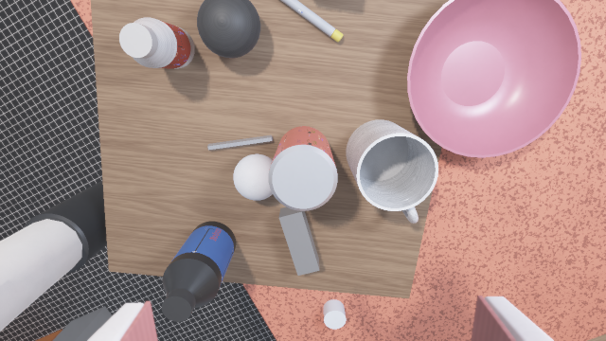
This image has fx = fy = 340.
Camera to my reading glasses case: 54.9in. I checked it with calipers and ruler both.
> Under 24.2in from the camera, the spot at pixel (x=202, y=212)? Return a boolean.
true
